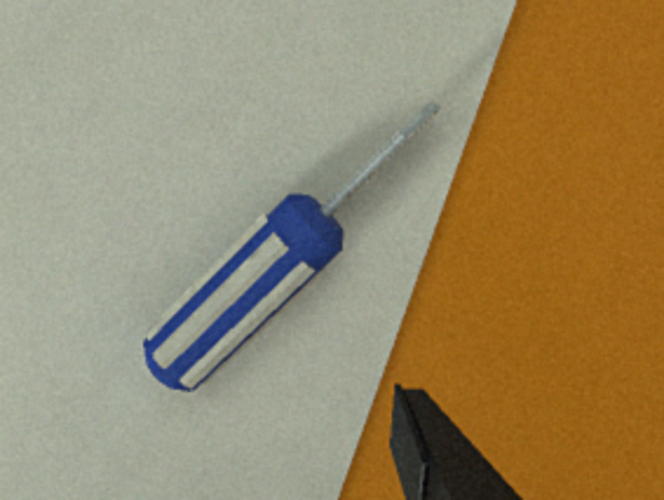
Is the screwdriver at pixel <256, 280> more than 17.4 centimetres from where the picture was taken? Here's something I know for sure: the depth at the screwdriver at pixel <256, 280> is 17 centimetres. no
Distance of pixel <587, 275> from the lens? approx. 20.7 centimetres
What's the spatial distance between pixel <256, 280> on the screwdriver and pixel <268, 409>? approx. 5.2 centimetres
